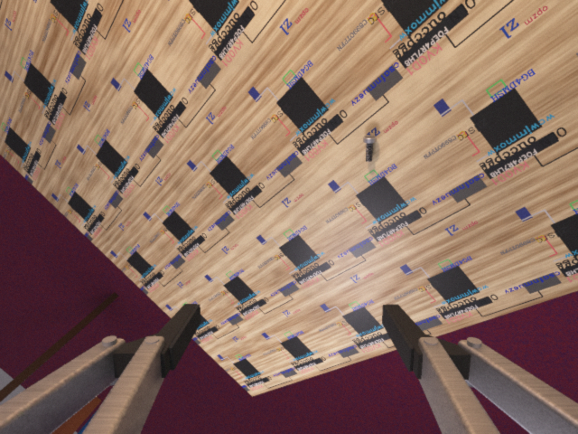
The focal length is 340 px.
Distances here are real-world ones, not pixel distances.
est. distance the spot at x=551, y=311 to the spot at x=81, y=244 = 222cm
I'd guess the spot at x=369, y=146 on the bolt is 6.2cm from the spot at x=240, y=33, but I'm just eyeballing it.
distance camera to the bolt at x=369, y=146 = 38.4cm
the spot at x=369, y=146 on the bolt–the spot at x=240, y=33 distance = 19.4cm
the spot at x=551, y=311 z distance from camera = 116.8cm
